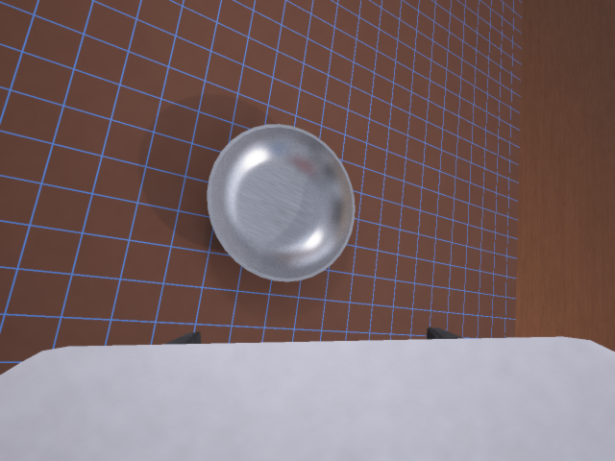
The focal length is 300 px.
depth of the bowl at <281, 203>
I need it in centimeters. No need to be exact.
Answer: roughly 30 cm
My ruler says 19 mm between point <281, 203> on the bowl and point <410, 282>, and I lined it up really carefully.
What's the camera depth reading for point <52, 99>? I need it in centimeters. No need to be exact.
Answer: roughly 23 cm
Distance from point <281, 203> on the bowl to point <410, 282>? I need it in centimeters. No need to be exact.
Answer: About 19 cm, going by the photo. Is 19 mm a typo?
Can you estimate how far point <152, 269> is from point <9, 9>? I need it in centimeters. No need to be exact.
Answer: roughly 22 cm
